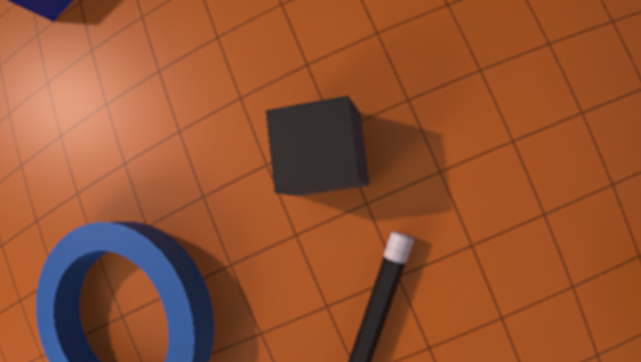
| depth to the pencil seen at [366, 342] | 22.8 centimeters |
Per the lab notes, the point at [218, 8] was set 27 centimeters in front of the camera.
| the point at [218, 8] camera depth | 27 centimeters |
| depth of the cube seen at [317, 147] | 21.5 centimeters |
